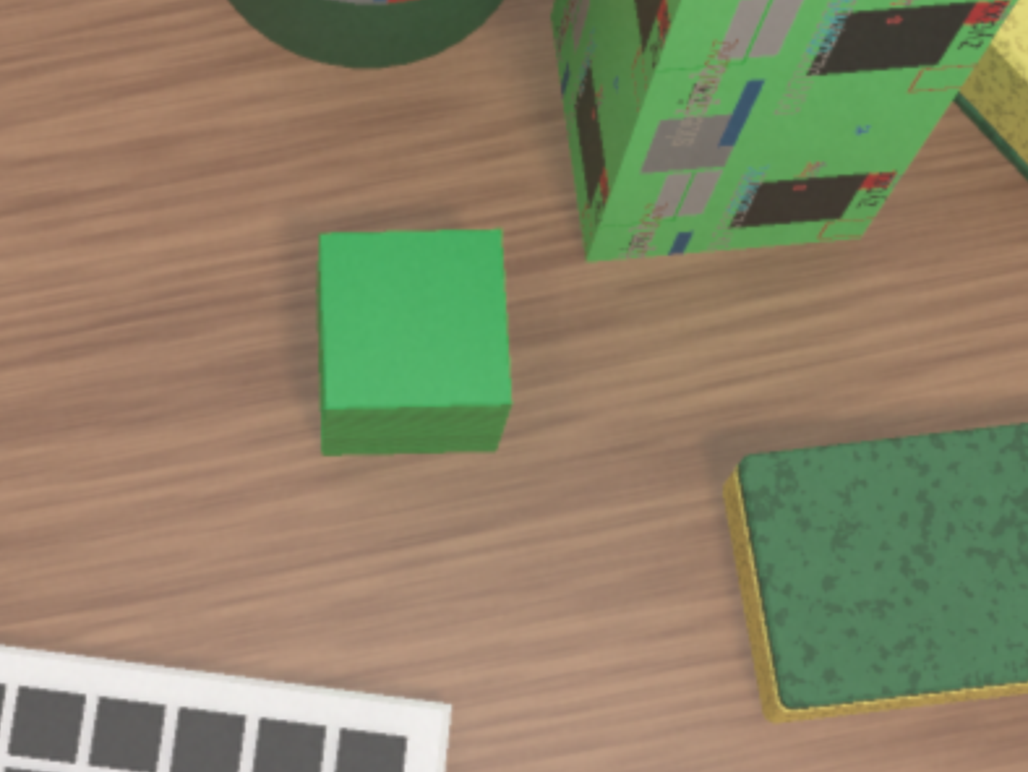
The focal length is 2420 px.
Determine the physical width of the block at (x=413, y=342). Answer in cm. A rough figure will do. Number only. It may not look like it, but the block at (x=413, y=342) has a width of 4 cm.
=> 4
